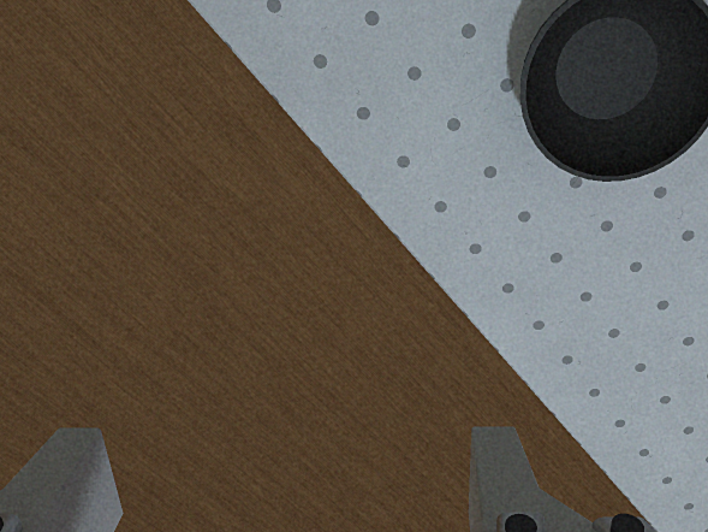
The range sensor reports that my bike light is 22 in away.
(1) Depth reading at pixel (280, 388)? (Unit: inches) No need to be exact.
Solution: Around 62 in.
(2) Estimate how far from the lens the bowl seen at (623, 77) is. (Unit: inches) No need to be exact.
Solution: Around 14 in.
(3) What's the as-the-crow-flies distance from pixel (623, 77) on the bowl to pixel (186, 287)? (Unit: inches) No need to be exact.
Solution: Around 48 in.
